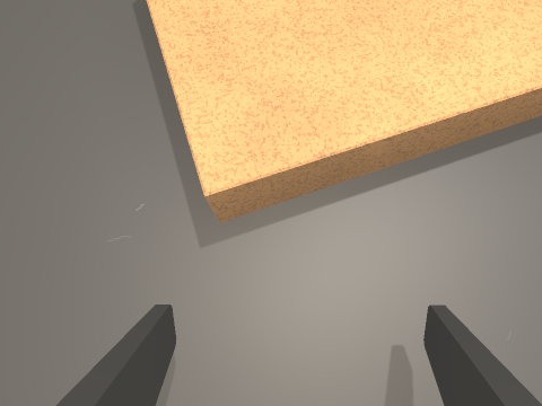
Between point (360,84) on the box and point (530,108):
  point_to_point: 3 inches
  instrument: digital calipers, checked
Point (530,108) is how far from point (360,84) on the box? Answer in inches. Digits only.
3
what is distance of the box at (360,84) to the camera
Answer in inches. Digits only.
6
